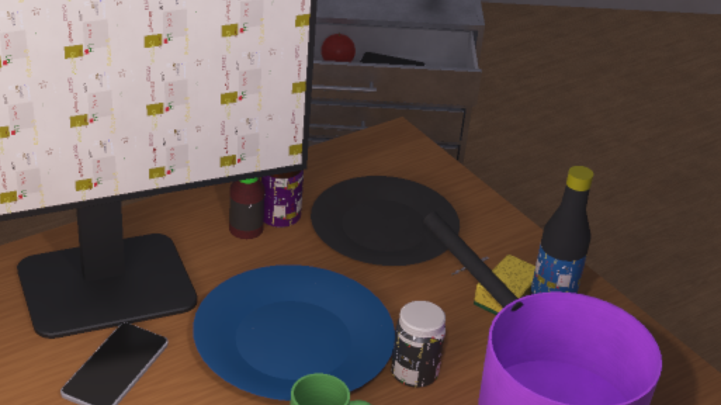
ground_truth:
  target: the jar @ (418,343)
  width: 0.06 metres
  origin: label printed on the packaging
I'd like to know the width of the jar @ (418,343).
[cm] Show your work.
Physical size ≈ 6.0 cm (given)
Answer: 6.0 cm
